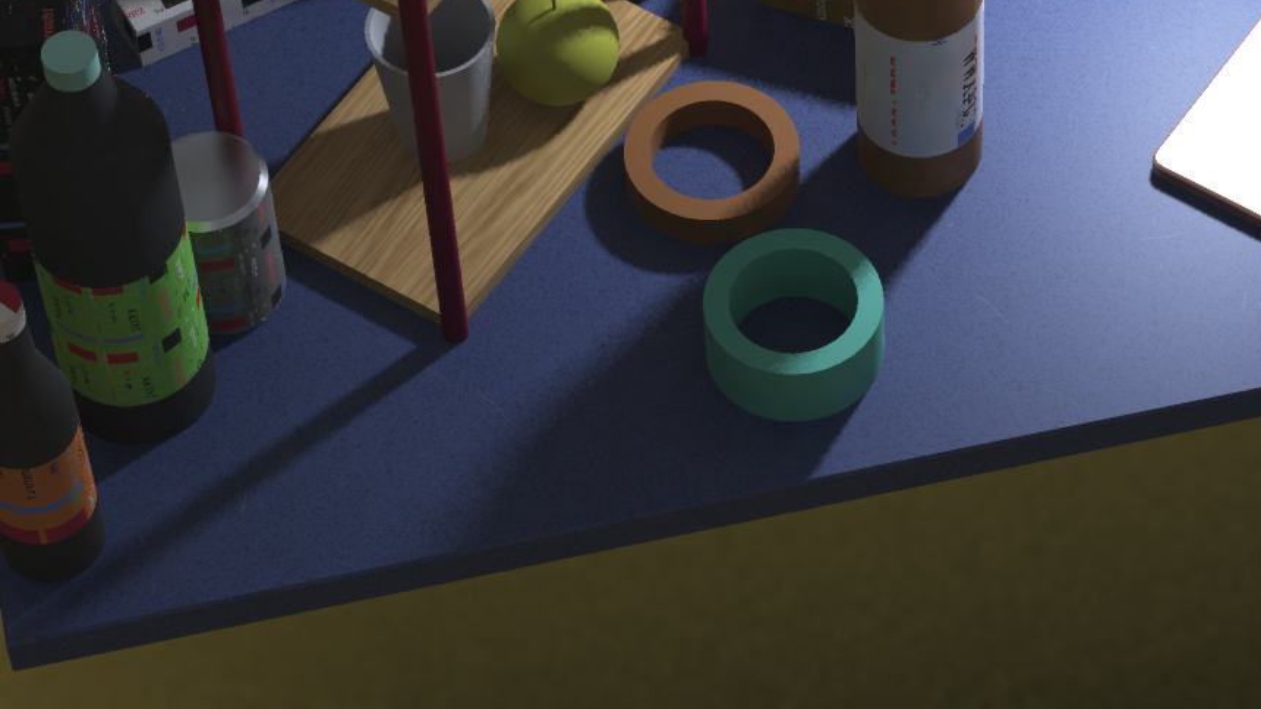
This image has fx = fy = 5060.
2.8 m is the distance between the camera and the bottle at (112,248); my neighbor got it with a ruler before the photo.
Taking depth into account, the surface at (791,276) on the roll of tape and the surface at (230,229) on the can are 0.33 m apart.
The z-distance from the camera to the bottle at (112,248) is 2.8 m.
